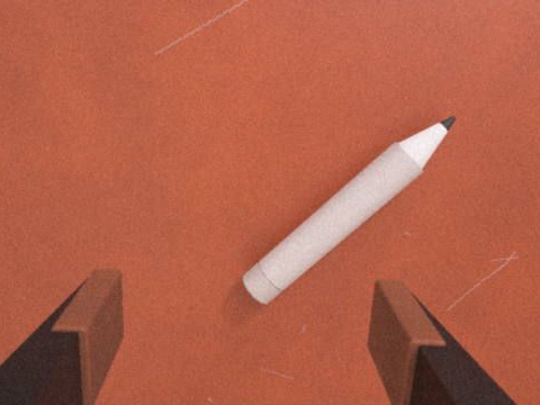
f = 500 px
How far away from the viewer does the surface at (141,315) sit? 267 millimetres.
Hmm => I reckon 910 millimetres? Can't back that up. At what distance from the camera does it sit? 267 millimetres.
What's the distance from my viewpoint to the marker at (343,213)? 231 millimetres.
